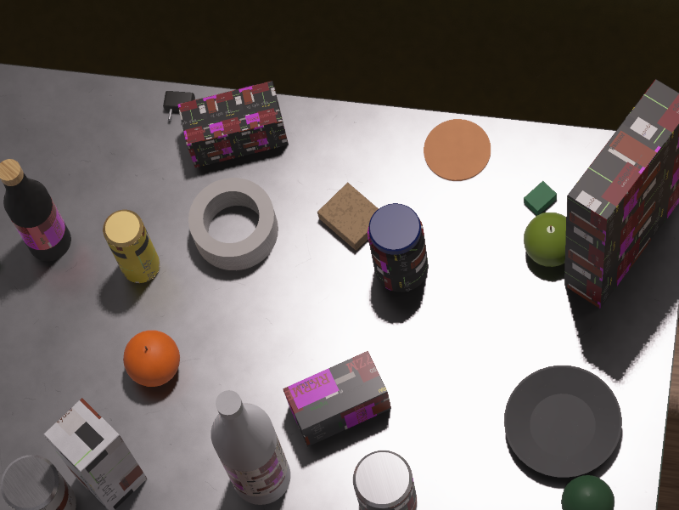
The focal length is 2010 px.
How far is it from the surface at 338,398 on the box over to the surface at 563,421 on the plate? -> Approx. 0.29 metres
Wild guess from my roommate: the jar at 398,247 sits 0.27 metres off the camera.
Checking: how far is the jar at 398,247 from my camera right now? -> Approx. 2.55 metres
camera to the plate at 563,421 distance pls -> Approx. 2.59 metres
